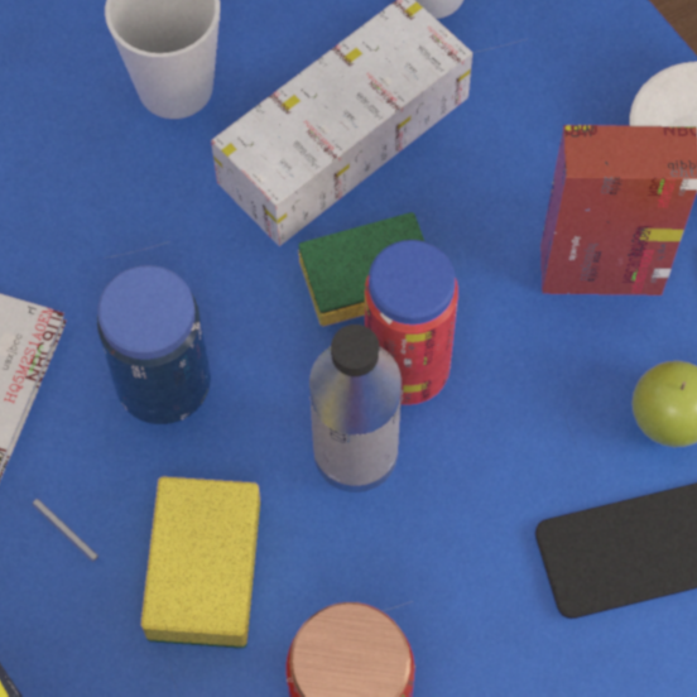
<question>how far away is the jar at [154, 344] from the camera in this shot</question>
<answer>124 cm.</answer>
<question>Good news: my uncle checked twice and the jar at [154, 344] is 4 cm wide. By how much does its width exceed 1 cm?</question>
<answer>3 cm.</answer>
